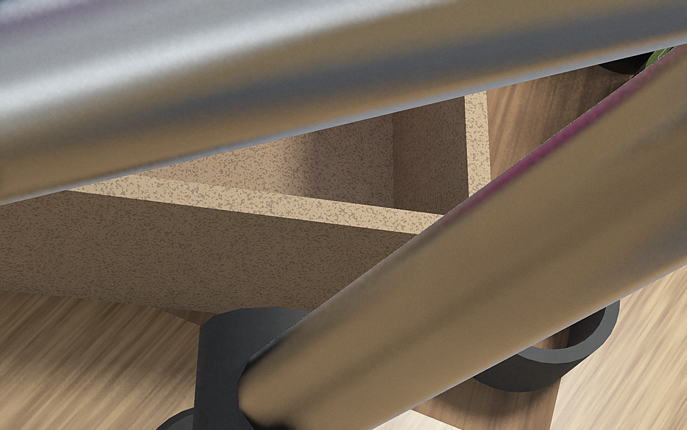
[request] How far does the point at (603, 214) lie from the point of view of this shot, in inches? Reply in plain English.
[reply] Roughly 12.2 inches.
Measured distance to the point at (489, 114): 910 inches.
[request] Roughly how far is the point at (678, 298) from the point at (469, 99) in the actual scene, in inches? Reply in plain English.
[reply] Somewhere around 8.5 inches.
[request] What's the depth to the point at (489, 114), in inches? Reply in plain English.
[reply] Roughly 30.6 inches. The 910 inches figure must have the wrong number or unit.
